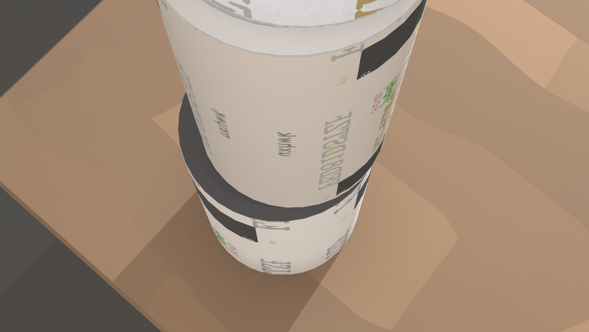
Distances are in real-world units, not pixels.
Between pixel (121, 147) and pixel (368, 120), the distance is 213 millimeters.
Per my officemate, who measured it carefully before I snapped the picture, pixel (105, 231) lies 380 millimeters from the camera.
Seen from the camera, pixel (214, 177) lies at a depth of 273 millimeters.
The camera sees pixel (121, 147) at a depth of 394 millimeters.
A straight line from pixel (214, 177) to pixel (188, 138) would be 18 millimeters long.
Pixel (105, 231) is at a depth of 380 millimeters.
